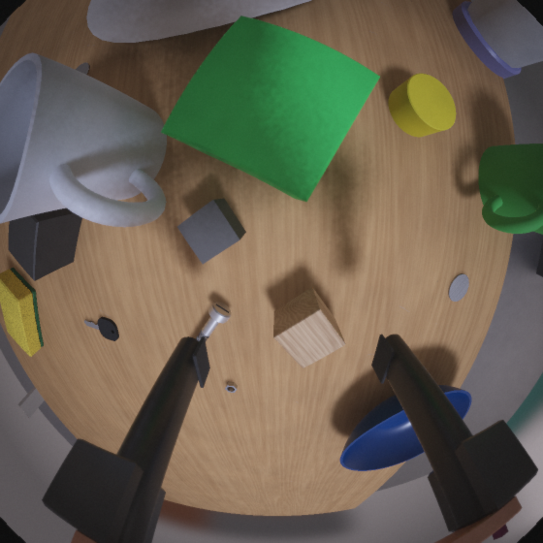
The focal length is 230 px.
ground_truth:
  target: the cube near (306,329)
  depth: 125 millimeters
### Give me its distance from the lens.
125 millimeters.

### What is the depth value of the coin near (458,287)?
146 millimeters from the camera.

